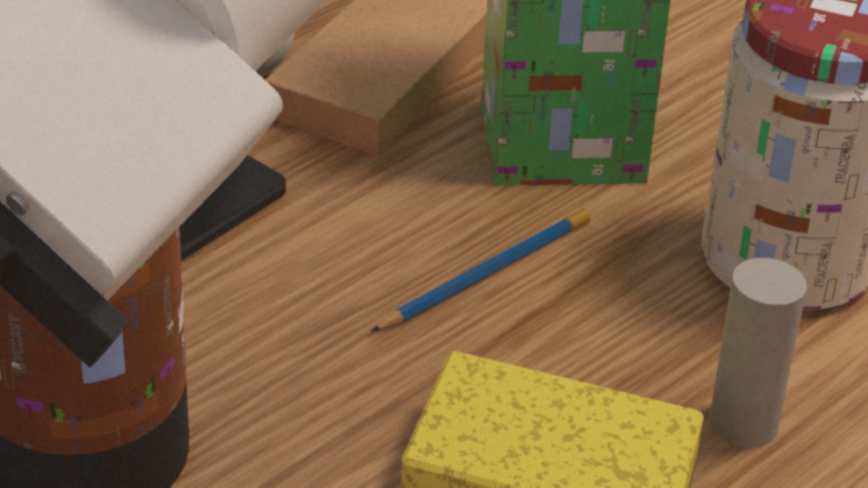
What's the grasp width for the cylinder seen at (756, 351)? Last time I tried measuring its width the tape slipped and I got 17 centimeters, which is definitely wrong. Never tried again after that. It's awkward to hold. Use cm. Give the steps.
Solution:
Depth ≈ 76.7 cm
Edge pixels: (721, 346), (792, 360)
Size in the image = sqrt((792 - 721)^2 + (360 - 346)^2) = 72 px
Focal length ≈ 1850 px
Physical size = depth * size in the image / focal length = 76.7 * 72 / 1850 = 3.0 cm
